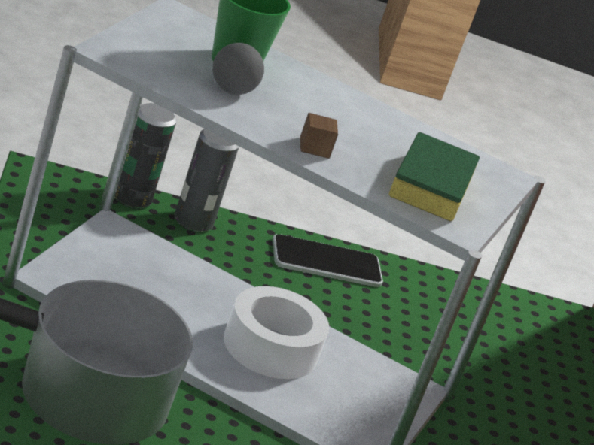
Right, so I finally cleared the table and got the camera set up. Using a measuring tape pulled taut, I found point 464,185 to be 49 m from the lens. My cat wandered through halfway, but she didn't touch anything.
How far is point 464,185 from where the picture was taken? It looks closer to 1.88 m, so I'd double-check that 49 m.
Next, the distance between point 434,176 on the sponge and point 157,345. 0.38 m.
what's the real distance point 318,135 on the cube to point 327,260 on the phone 0.47 m.
